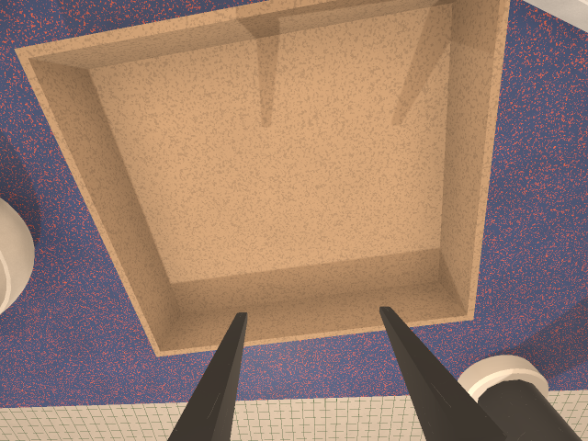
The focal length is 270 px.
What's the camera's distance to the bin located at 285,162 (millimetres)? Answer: 219
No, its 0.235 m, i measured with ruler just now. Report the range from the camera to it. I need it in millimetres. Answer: 235
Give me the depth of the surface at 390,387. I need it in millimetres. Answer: 343
